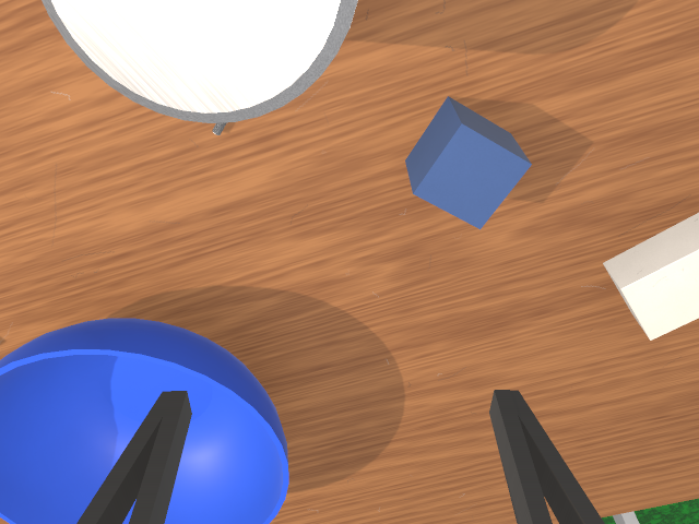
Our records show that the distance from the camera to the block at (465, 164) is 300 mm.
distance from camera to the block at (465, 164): 300 mm
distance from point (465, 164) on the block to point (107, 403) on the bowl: 321 mm
